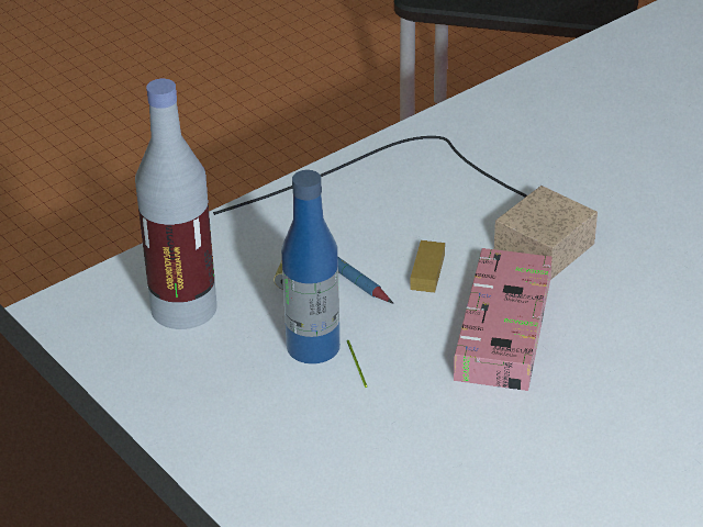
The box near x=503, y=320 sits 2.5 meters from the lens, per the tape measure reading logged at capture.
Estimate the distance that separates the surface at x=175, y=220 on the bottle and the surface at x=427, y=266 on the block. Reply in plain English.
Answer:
As the crow flies, the surface at x=175, y=220 on the bottle to the surface at x=427, y=266 on the block is 0.44 meters.
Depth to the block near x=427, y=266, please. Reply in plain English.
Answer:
The range from the camera to the block near x=427, y=266 is 2.65 meters.
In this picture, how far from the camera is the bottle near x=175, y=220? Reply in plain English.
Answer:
The camera is separated from the bottle near x=175, y=220 by 2.44 meters.
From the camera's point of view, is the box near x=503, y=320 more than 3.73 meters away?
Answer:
No
